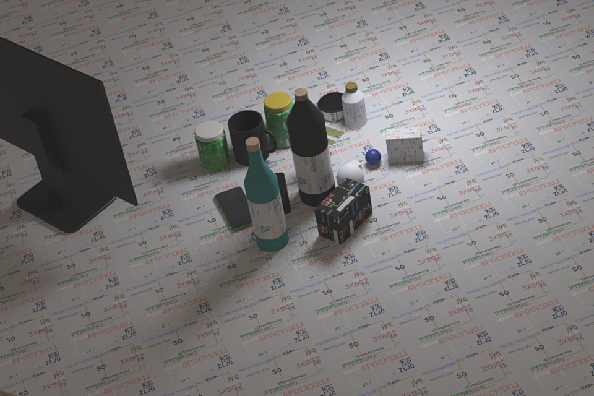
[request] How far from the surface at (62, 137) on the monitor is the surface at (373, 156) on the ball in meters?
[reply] 0.75 meters
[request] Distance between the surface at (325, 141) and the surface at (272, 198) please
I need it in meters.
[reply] 0.2 meters
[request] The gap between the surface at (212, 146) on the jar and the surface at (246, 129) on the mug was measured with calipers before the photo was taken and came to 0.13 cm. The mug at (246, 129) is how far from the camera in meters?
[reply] 3.45 meters
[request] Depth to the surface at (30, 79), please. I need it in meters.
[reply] 3.14 meters
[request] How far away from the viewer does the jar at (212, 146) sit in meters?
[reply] 3.36 meters
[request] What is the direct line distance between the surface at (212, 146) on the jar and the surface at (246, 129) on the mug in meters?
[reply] I think there's been a mix-up: it looks like 0.13 meters, not 0.13 cm.
